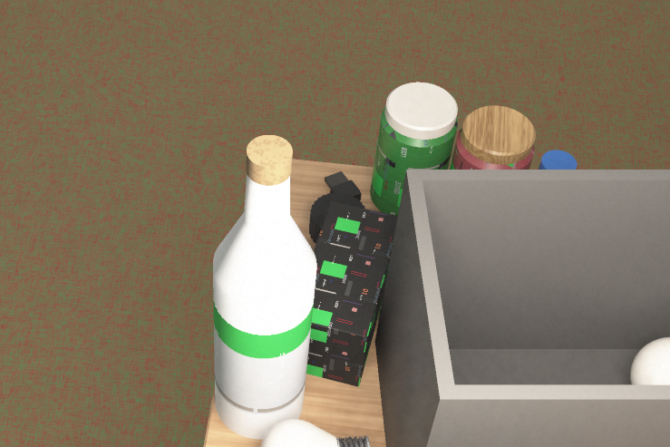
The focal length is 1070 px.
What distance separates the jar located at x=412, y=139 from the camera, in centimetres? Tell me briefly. 97.5cm, roughly.
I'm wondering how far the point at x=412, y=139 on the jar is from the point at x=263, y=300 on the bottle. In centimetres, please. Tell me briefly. That's roughly 29.4cm.
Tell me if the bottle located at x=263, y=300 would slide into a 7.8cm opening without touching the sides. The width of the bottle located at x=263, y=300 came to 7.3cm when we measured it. Yep
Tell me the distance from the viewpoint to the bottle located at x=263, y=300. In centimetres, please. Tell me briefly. The depth is 76.2cm.
